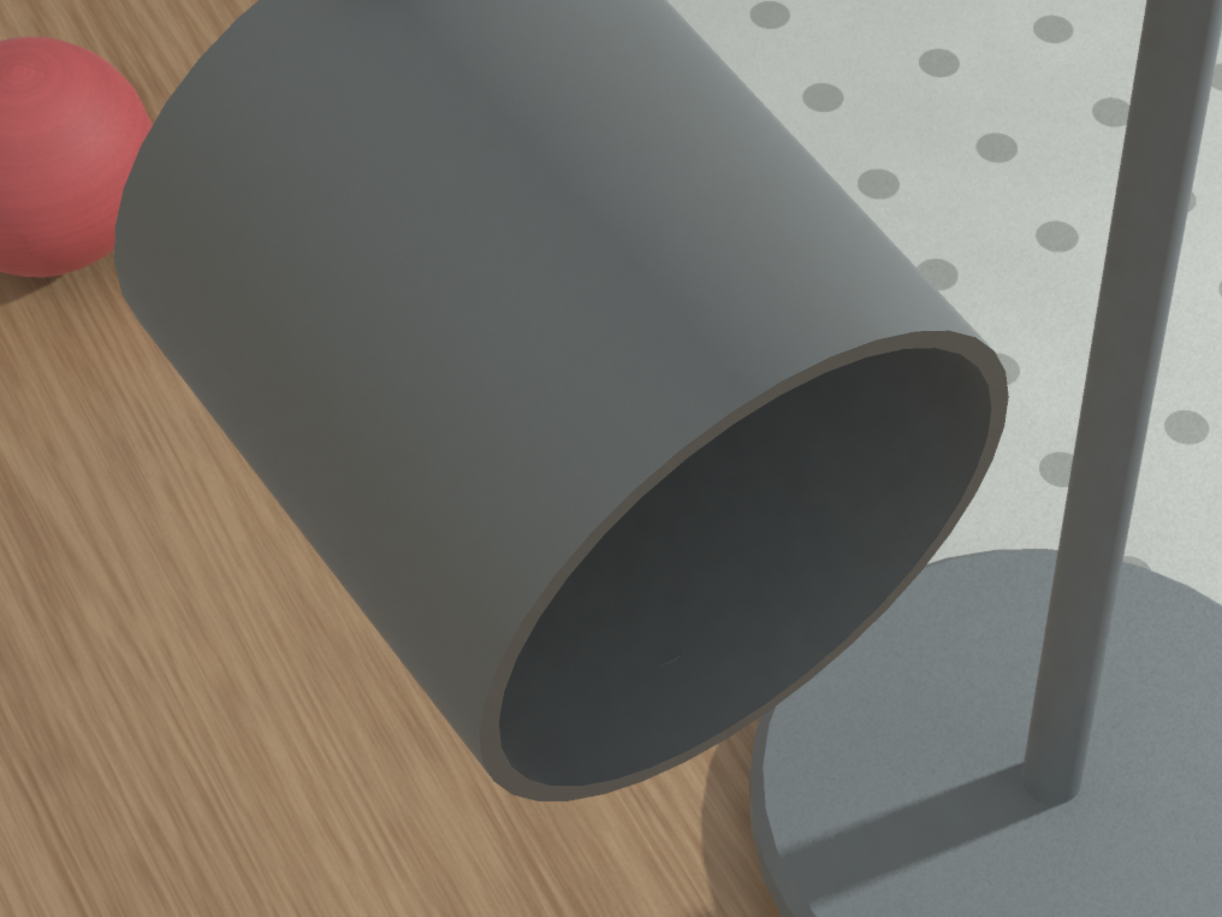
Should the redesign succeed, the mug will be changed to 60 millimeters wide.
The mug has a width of 84 millimeters.
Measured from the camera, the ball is 847 millimeters away.
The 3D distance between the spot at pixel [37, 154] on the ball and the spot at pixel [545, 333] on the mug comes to 467 millimeters.
